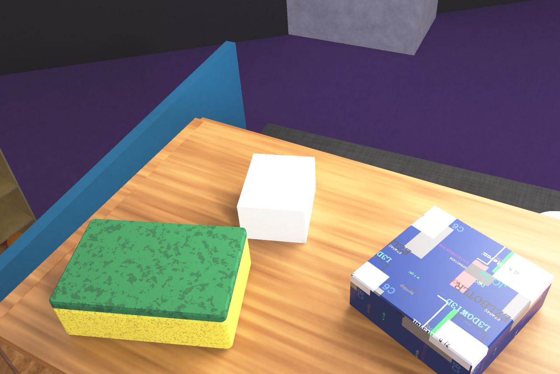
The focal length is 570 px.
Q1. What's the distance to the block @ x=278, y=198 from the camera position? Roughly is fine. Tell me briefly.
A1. 36 cm or so.

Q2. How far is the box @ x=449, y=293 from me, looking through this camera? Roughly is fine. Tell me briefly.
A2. 29 cm.

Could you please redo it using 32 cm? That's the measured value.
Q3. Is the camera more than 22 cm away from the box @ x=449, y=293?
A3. yes

